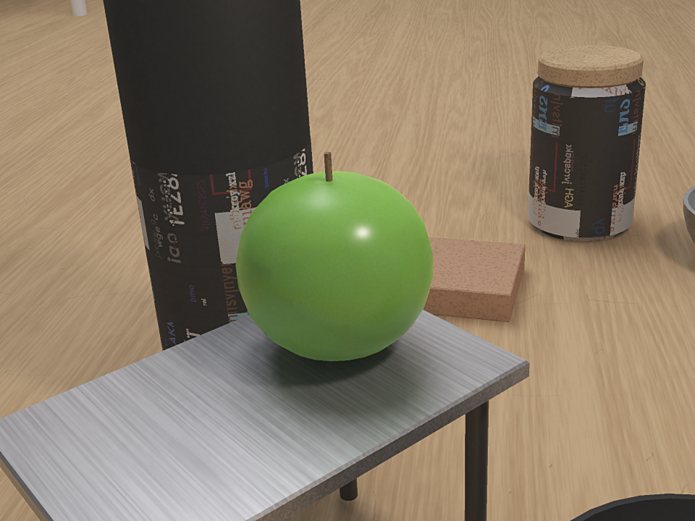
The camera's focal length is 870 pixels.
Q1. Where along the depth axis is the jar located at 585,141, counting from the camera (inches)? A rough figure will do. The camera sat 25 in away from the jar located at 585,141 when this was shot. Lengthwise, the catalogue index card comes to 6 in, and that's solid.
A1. 25 in

